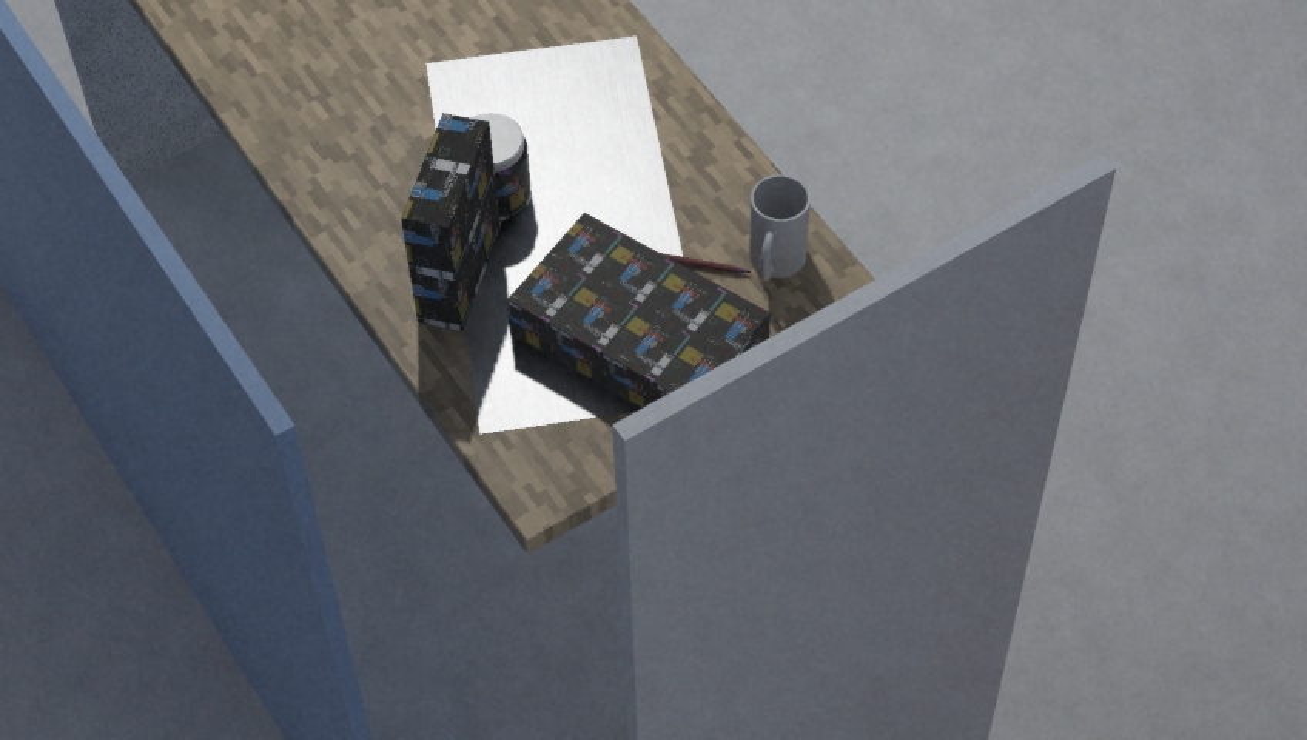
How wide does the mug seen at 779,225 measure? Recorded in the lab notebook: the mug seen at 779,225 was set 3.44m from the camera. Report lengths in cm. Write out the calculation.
Distance ~ 344.0 cm, as given
Edge pixels: (751, 226), (808, 228)
Span in pixels = sqrt((808 - 751)**2 + (228 - 226)**2) = 57 px
Focal length ~ 2470 px
Actual span = distance * span in pixels / focal length = 344.0 * 57 / 2470 = 7.9 cm
